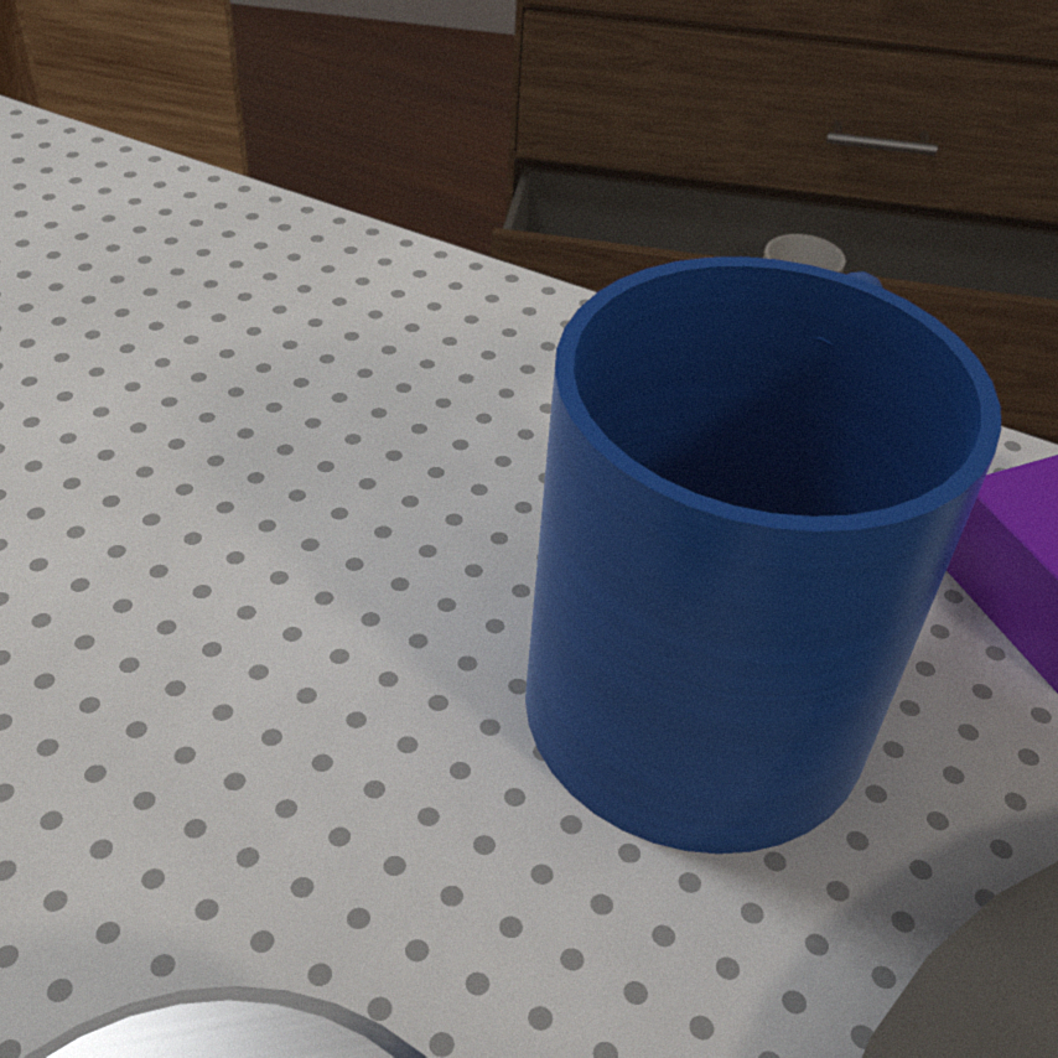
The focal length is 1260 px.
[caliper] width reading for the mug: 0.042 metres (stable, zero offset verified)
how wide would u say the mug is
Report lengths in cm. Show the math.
Real span: about 4.2 cm (from the question)
No estimate is needed, so the answer is 4.2 cm.
